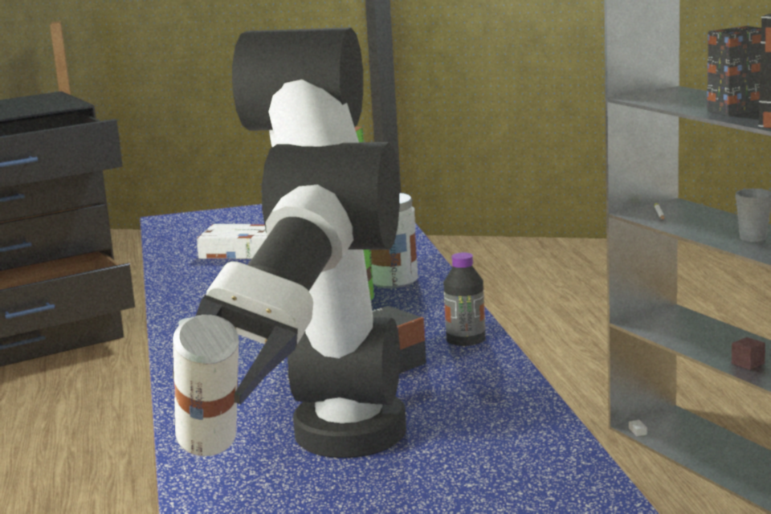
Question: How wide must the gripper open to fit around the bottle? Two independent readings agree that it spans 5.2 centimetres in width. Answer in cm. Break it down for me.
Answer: Actual size ≈ 5.2 cm, as given
No estimate is needed, so the answer is 5.2 cm.
